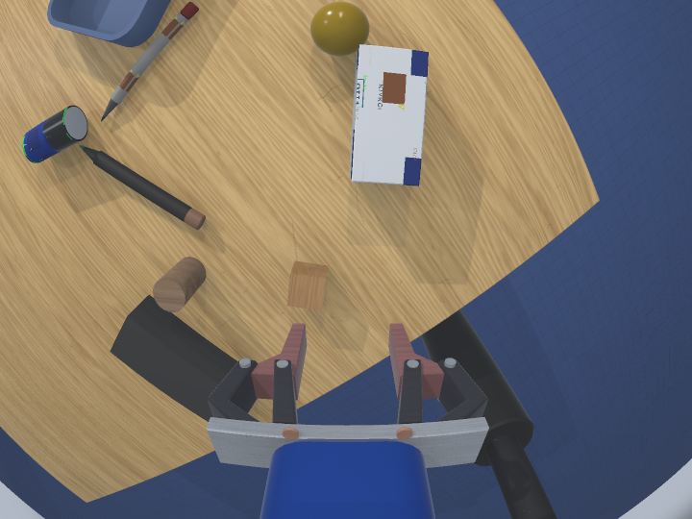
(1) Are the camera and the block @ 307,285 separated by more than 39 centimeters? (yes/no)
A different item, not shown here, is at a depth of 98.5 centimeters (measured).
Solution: No
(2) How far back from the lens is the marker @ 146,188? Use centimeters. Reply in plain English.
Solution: About 23.4 centimeters from the camera.
